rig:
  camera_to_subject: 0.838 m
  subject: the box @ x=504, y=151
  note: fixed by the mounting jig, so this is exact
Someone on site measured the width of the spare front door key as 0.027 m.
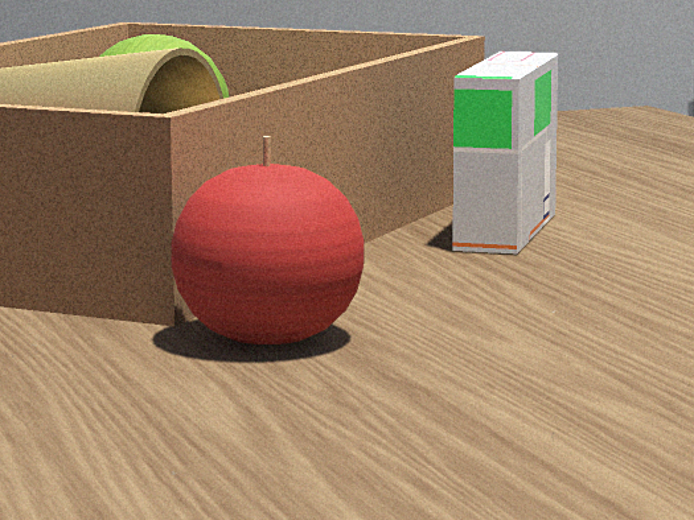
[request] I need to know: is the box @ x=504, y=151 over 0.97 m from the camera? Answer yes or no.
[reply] No
